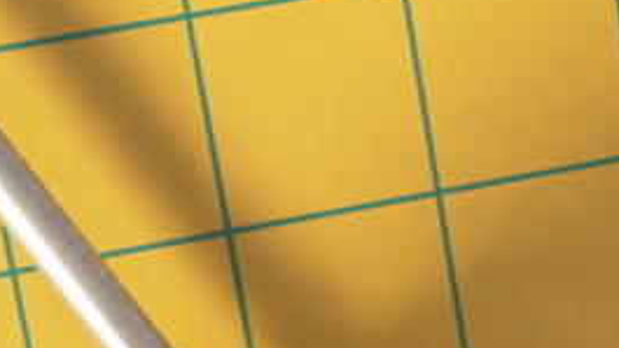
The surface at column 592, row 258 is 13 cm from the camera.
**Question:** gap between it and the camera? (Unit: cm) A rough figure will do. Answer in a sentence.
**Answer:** The surface at column 592, row 258 has a depth from the camera of 13 cm.

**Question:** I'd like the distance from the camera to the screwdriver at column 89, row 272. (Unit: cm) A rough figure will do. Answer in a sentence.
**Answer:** The screwdriver at column 89, row 272 has a depth from the camera of 11 cm.

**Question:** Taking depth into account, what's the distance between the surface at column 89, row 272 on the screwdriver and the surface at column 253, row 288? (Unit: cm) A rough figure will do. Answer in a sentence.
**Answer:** As the crow flies, the surface at column 89, row 272 on the screwdriver to the surface at column 253, row 288 is 2 cm.

